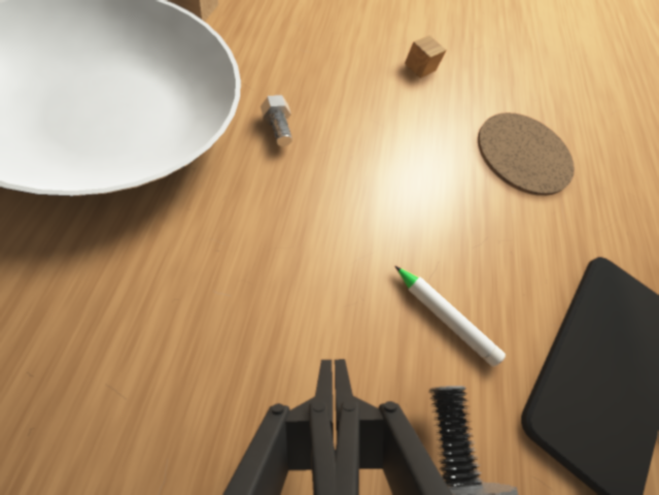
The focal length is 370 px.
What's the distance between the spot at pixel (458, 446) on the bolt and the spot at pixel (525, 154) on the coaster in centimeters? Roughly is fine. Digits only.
25

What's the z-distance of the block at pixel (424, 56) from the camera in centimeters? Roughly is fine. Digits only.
33

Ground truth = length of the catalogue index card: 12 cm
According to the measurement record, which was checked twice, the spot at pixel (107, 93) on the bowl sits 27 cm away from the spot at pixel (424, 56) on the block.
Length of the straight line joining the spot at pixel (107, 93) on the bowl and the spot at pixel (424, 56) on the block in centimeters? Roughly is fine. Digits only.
27

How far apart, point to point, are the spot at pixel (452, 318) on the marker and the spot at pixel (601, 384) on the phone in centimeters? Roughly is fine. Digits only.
11

